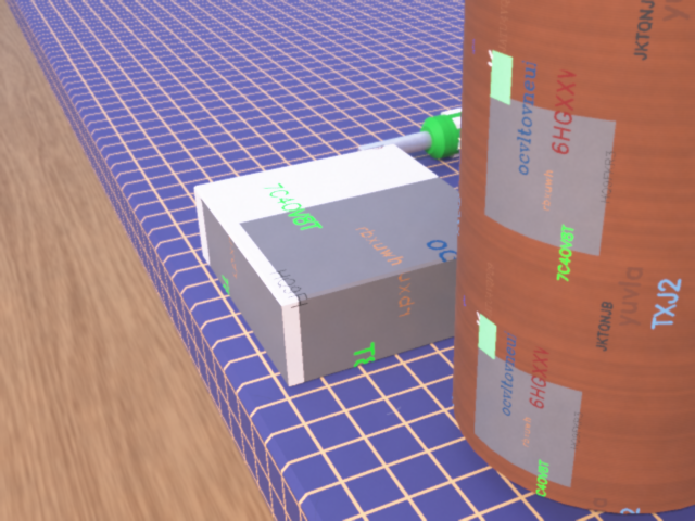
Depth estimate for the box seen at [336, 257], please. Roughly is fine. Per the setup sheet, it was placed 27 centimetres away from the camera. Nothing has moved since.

27 centimetres

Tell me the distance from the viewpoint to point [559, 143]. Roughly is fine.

Approx. 17 centimetres

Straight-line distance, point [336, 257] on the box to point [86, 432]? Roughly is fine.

Approx. 130 centimetres

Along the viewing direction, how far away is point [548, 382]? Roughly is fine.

Approx. 20 centimetres

